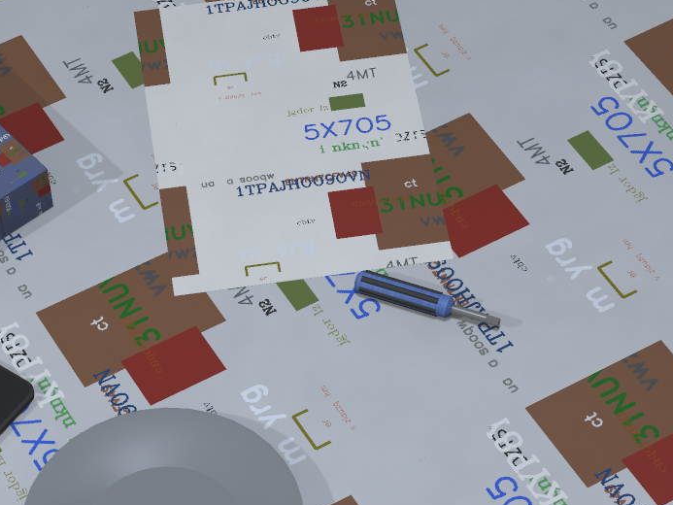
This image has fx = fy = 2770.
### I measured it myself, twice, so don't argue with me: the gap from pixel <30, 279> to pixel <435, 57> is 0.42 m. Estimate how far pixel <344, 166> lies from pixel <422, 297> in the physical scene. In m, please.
0.17 m

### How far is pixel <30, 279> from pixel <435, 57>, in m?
0.42 m

